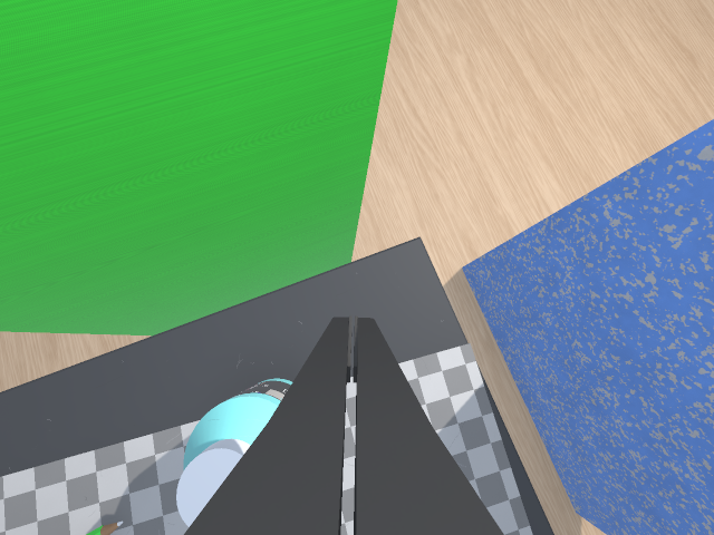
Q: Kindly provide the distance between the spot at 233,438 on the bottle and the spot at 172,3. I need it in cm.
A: 21 centimetres
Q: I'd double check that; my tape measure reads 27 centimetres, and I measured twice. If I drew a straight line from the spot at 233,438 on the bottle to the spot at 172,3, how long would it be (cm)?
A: 27 centimetres
